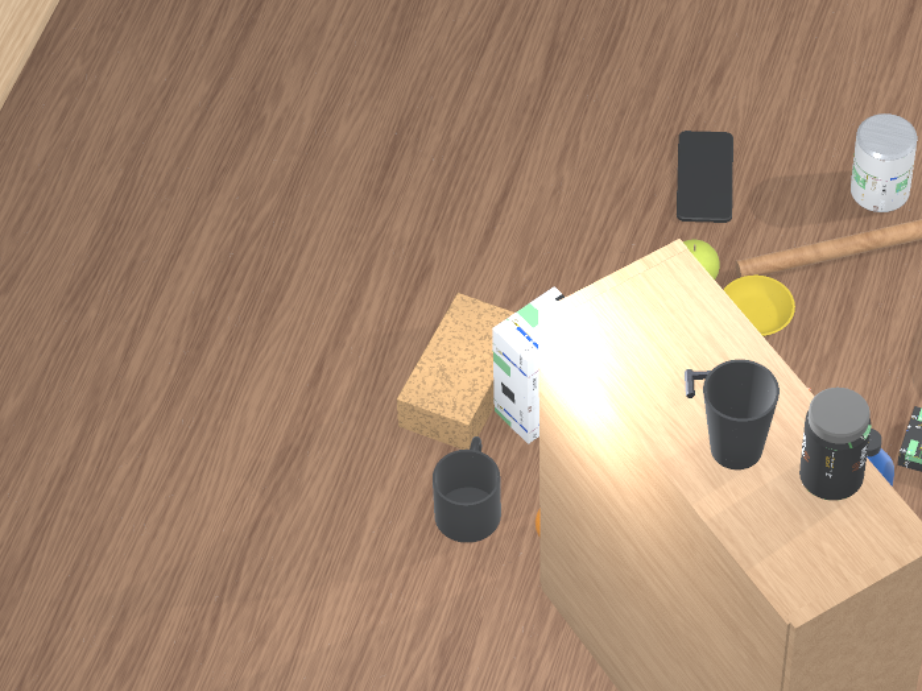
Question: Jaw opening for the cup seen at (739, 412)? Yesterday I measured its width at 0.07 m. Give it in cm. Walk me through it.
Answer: Physical span = 7.0 cm (your figure)
There's nothing to calculate: the width is 7.0 cm.
